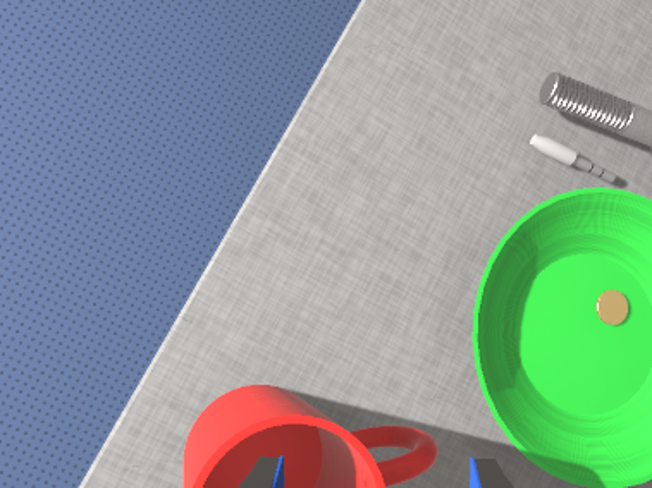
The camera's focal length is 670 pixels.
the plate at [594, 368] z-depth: 382 millimetres.
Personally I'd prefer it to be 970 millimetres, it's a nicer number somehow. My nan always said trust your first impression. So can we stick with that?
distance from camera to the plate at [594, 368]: 382 millimetres.
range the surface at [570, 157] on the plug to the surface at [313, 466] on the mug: 227 millimetres.
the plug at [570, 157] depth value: 387 millimetres.
